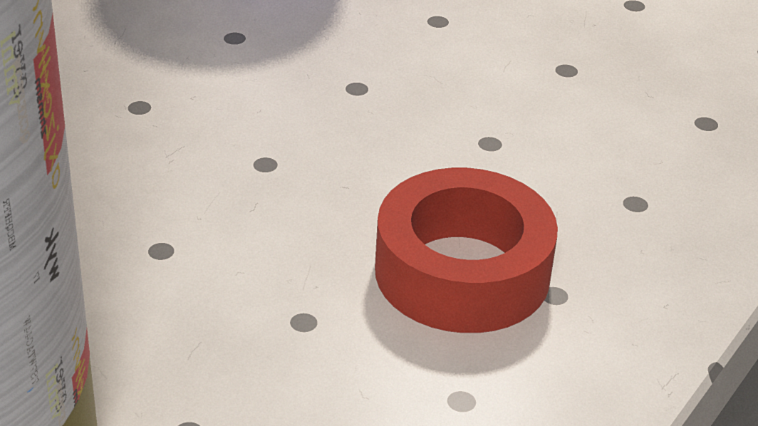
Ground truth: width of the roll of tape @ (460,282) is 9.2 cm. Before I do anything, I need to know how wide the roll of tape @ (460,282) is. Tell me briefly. In reality, the roll of tape @ (460,282) is 9.2 cm wide.
